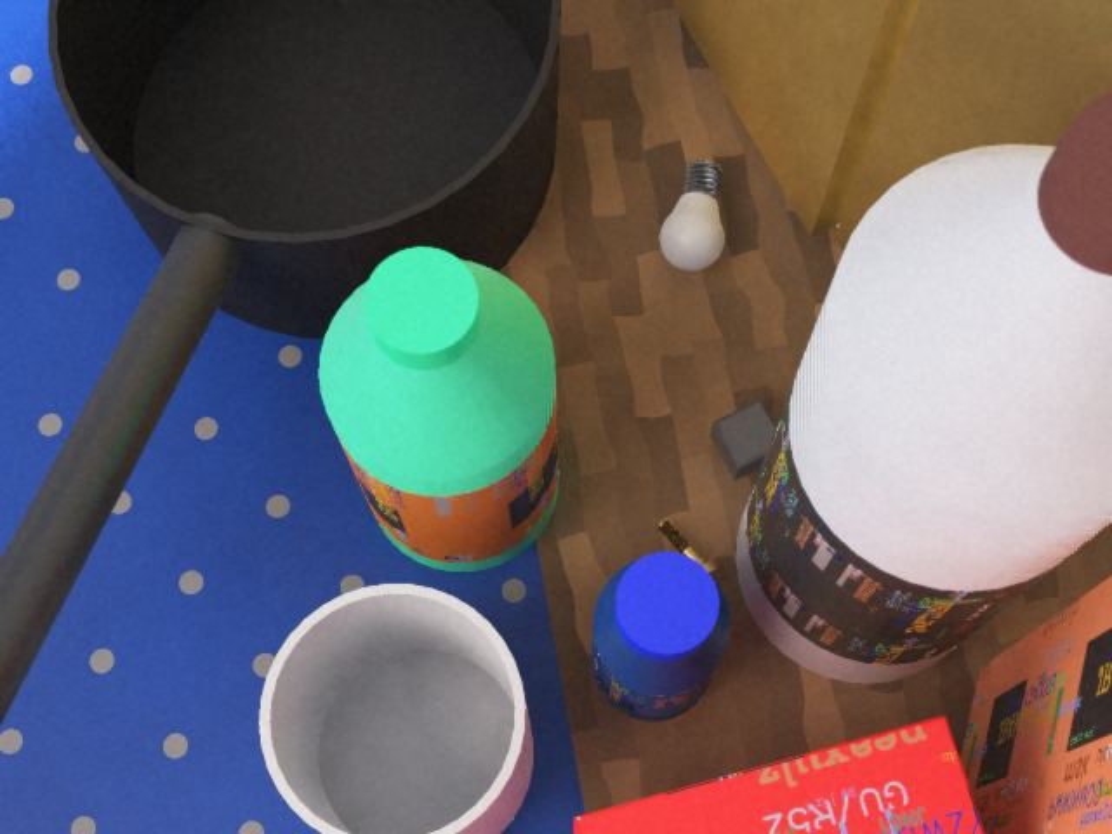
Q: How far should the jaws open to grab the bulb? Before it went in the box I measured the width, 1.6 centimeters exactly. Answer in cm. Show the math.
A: Physical size ~ 1.6 cm (your figure)
There's nothing to calculate: the width is 1.6 cm.
